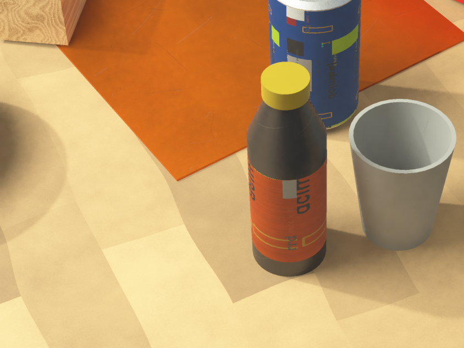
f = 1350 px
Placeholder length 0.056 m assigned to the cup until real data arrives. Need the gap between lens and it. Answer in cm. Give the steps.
True size ≈ 10.3 cm
Edge pixels: (373, 243), (412, 100)
Size in pixels = √((412 − 373)² + (243 − 100)²) = 148 px
Depth = focal length × true size / size in pixels = 1350 × 10.3 / 148 = 94.0 cm
